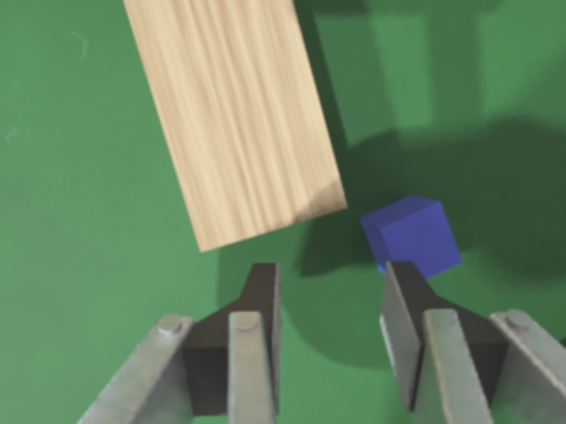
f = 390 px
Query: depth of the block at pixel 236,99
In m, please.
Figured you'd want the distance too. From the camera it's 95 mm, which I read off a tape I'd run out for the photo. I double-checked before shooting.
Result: 0.095 meters
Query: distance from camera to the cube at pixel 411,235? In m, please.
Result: 0.106 meters
